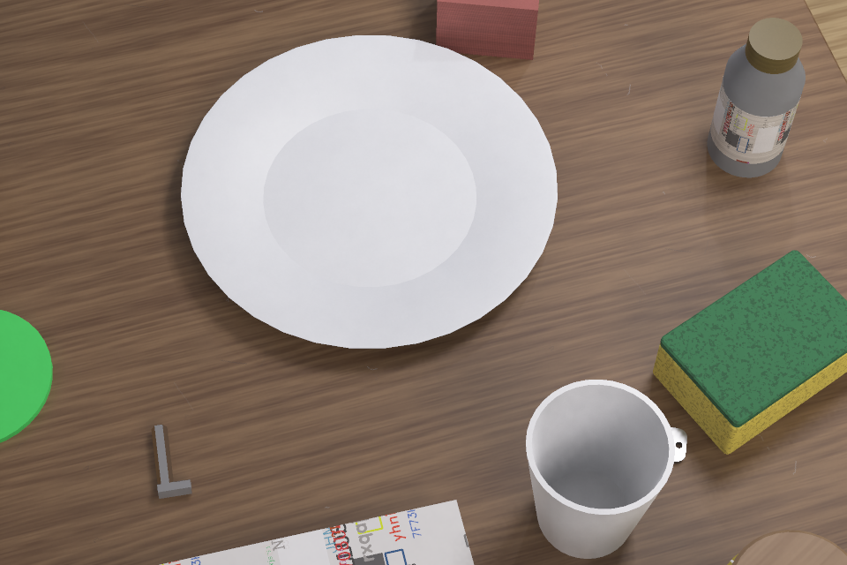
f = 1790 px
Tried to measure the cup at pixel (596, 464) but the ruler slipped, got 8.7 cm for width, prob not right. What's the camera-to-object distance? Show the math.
Real size ≈ 7.3 cm
Edge pixels: (529, 422), (649, 505)
Size in the image = √((649 − 529)² + (505 − 422)²) = 146 px
Distance from the camera = focal length × real size / size in the image = 1790 × 7.3 / 146 = 89.5 cm
